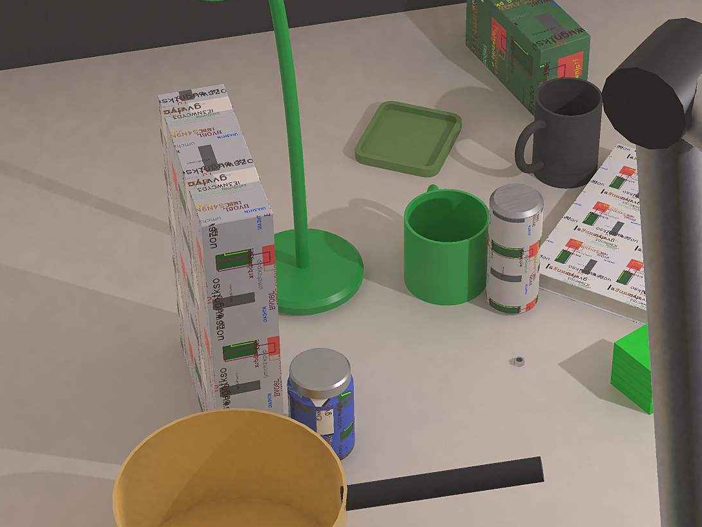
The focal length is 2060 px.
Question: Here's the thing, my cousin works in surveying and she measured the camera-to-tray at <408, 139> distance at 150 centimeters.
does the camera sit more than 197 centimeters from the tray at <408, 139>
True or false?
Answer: False.

